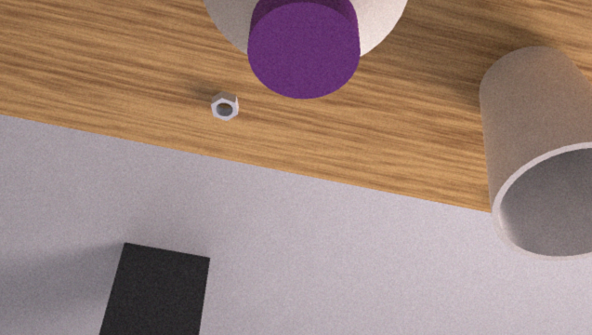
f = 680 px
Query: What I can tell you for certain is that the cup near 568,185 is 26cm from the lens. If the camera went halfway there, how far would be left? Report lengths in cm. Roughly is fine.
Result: It works out to 13cm.
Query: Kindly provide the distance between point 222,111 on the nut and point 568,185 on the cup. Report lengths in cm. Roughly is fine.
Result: 14cm
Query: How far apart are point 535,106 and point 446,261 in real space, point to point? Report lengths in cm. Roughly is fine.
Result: 120cm
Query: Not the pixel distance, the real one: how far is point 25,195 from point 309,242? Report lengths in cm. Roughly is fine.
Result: Straight line: 55cm.
